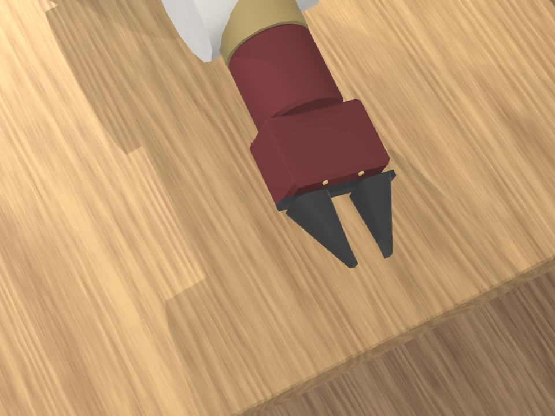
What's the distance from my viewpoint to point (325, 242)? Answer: 1050 mm
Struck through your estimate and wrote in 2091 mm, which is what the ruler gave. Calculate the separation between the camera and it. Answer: 2091 mm
